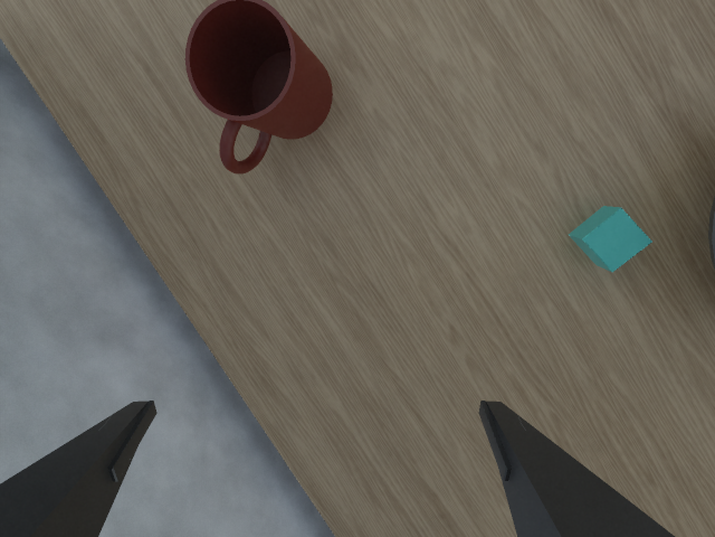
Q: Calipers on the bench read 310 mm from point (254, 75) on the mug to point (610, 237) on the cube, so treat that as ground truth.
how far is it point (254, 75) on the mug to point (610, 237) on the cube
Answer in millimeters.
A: 310 mm
